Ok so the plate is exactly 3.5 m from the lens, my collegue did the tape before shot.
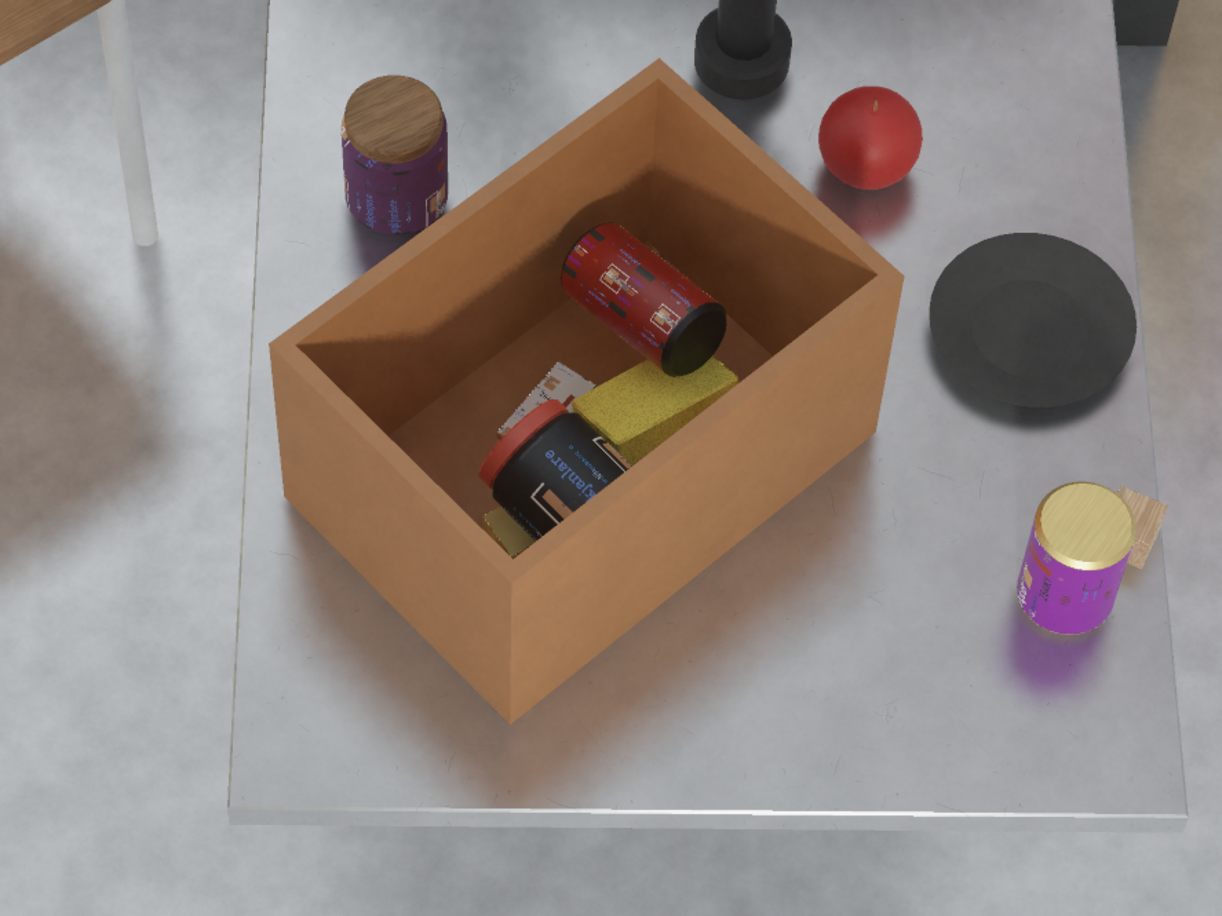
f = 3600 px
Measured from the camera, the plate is 3.5 m away.
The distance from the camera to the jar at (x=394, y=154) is 3.4 m.
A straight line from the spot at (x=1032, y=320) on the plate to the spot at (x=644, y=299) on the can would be 0.4 m long.
